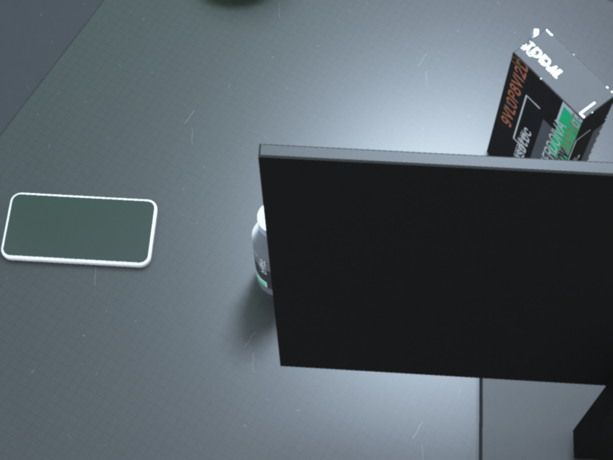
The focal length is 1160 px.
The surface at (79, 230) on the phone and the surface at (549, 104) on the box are 46.1 centimetres apart.
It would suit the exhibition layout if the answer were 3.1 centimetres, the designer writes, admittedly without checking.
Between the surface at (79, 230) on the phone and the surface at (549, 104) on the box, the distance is 46.1 centimetres.
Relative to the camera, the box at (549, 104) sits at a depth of 101.1 centimetres.
